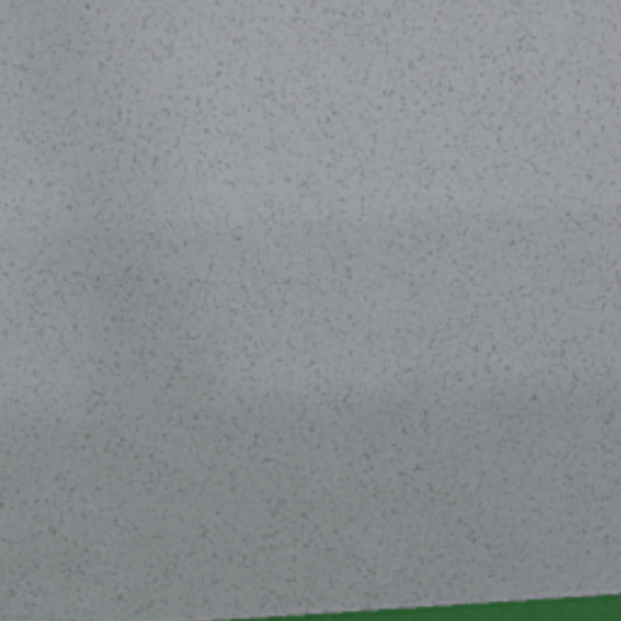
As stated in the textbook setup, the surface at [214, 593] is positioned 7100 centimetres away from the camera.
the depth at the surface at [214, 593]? I think there's been a mix-up: it looks like 83.5 centimetres, not 7100 centimetres.
